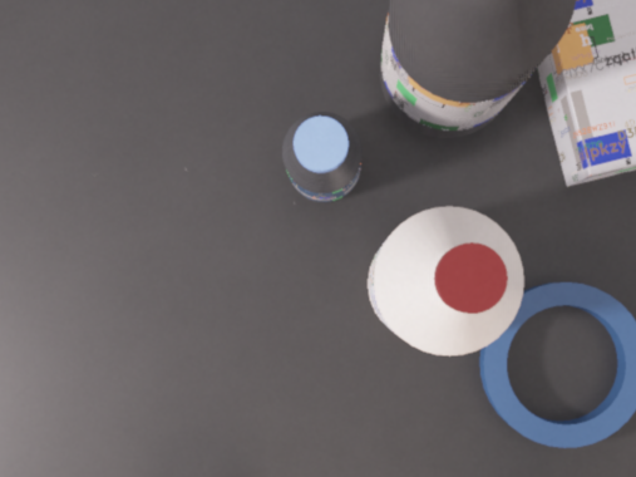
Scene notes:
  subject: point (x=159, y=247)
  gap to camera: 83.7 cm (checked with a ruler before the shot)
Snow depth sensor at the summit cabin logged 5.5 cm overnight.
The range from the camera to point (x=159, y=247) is 83.7 cm.
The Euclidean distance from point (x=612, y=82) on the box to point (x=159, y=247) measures 30.8 cm.
